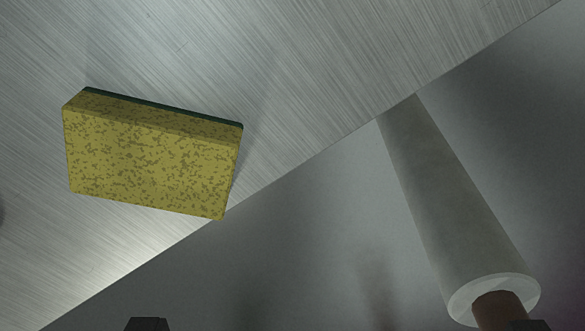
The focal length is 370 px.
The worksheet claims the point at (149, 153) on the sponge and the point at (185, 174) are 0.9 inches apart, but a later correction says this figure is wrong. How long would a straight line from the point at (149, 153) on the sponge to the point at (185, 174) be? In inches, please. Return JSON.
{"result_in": 1.1}
